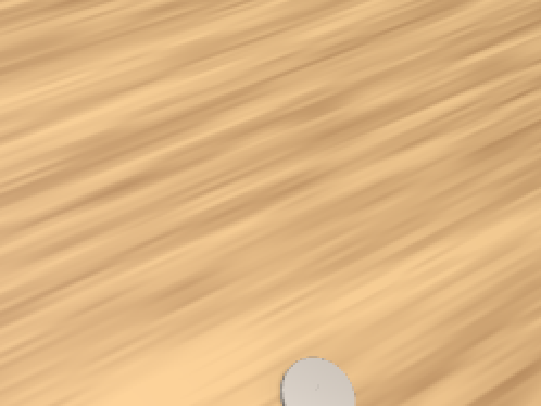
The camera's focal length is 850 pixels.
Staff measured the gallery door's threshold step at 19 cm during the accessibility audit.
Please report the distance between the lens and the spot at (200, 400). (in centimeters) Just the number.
21
